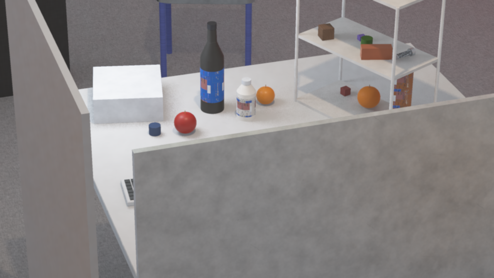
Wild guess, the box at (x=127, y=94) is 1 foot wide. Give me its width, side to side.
about 0.7 feet
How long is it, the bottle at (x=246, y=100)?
about 0.5 feet
